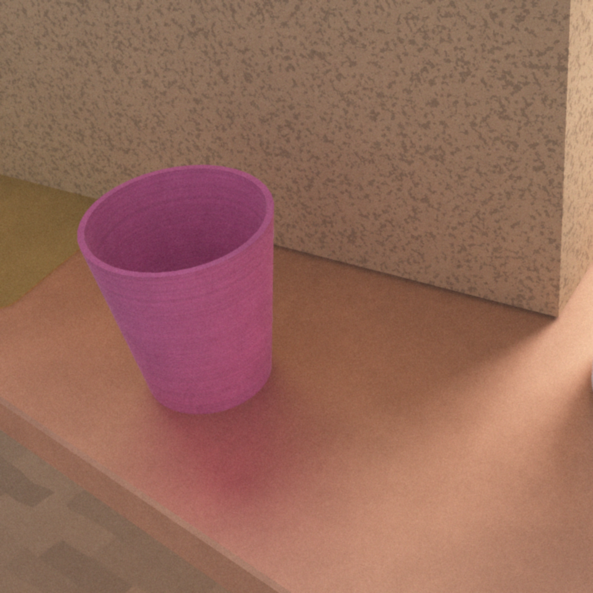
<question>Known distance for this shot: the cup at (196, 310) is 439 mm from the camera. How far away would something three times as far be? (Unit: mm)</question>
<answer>1317 mm</answer>
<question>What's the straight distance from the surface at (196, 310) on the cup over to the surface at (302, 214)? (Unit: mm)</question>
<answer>137 mm</answer>
